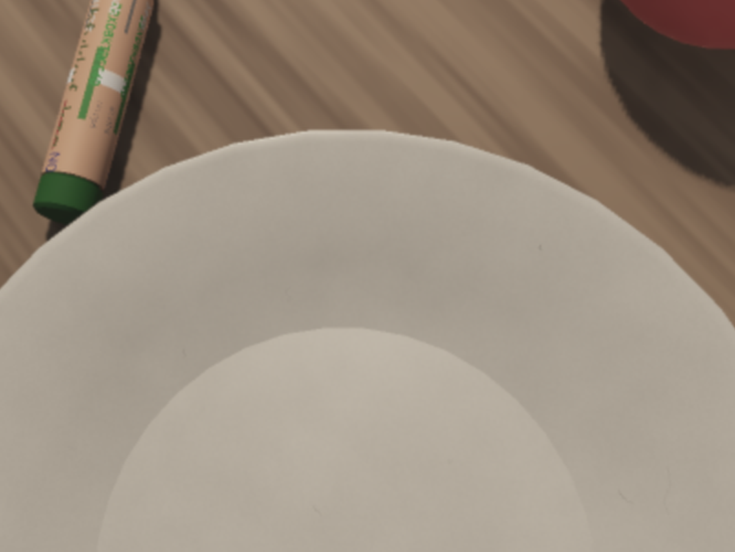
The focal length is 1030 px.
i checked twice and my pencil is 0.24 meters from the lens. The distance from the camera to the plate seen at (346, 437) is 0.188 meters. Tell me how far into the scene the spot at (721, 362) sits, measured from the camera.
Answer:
0.174 meters
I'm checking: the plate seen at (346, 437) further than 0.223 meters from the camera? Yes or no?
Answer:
no
